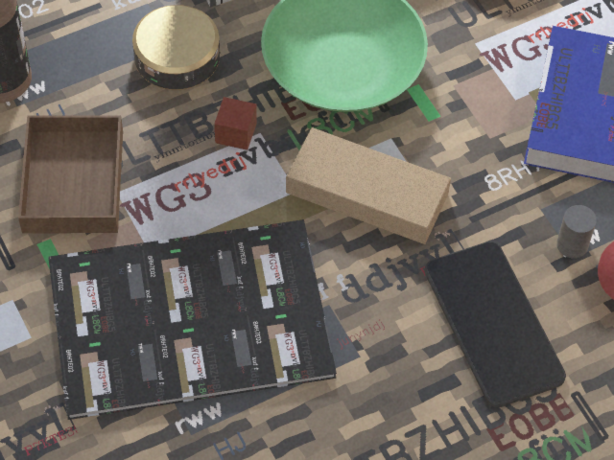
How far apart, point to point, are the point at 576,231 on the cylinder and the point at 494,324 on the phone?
0.4 feet
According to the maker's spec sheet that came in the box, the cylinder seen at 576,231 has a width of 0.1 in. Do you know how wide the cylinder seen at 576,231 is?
0.1 in can't be right. It looks like about 0.1 feet.
